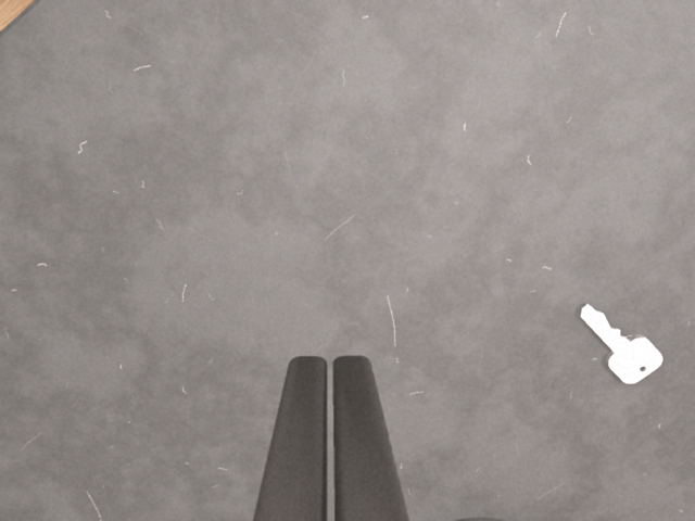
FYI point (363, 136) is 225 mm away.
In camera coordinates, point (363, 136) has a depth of 225 mm.
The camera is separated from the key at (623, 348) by 264 mm.
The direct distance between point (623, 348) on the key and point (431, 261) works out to 93 mm.
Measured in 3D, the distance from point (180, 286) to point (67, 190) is 54 mm.
